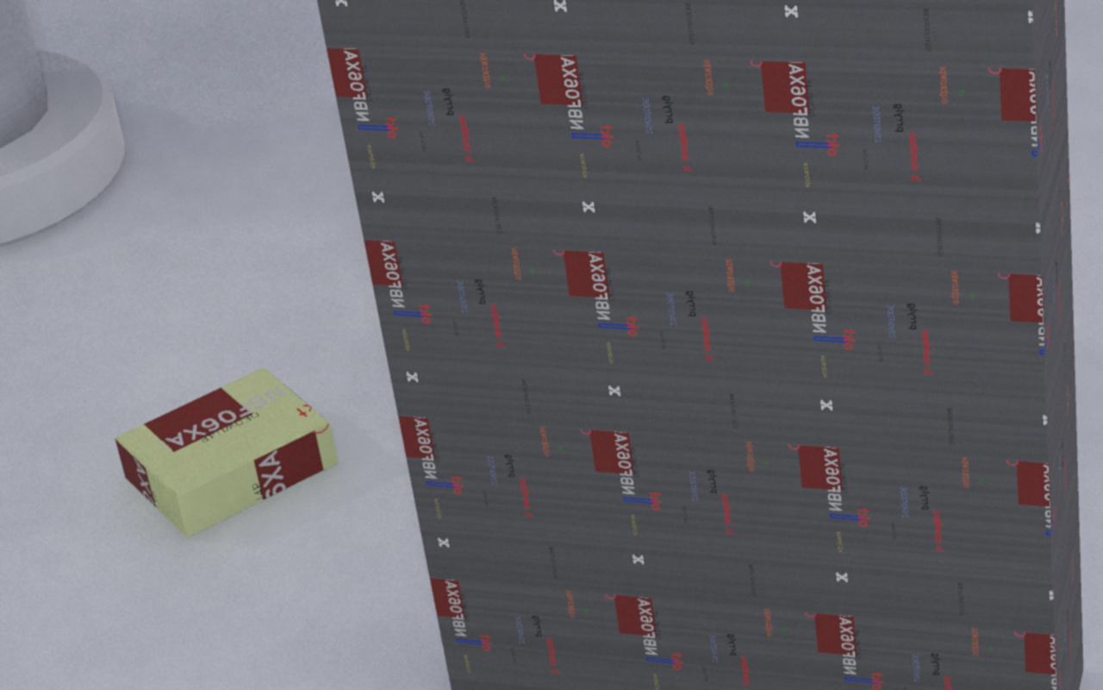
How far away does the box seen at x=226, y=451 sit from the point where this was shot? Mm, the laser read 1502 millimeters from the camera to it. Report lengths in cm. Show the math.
Distance ~ 150.2 cm (given)
Answer: 150.2 cm
